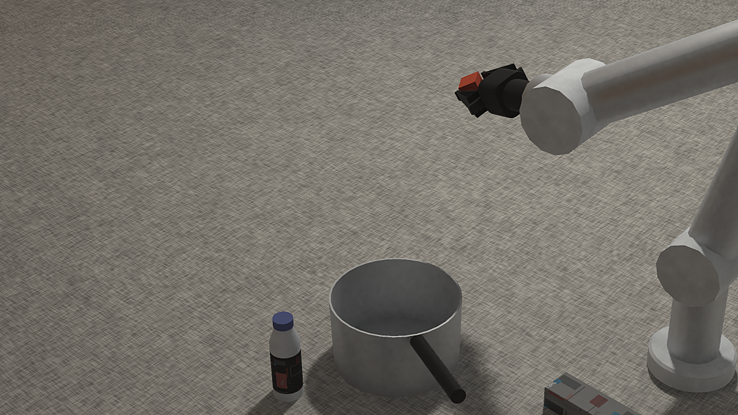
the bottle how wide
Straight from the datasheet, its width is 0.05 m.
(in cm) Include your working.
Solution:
Physical size = 5.0 cm (given)
There's nothing to calculate: the width is 5.0 cm.
